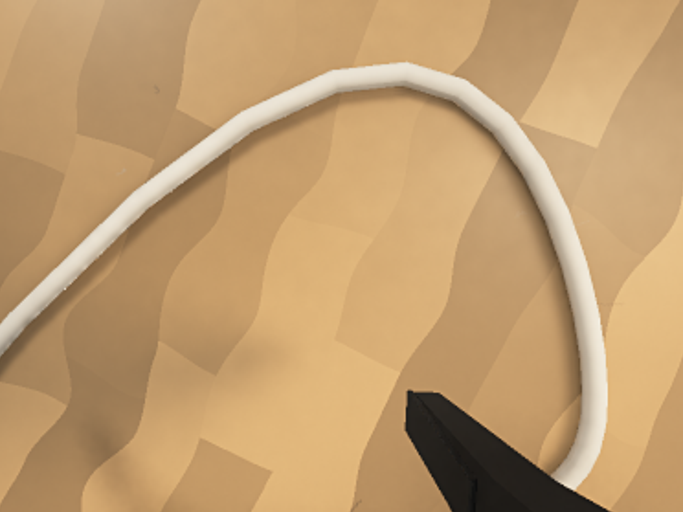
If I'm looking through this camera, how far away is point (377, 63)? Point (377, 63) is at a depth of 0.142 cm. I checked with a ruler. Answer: It looks closer to 0.142 m, so I'd double-check that 0.142 cm.
